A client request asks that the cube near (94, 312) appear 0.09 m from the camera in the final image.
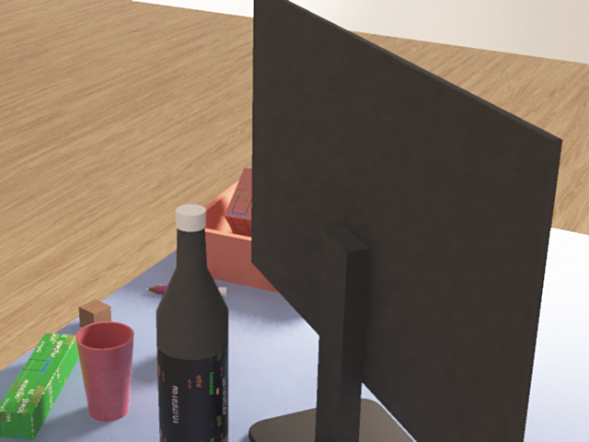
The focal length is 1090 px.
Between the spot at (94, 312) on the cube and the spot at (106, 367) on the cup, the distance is 0.23 m.
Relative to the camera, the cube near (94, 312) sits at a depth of 1.45 m.
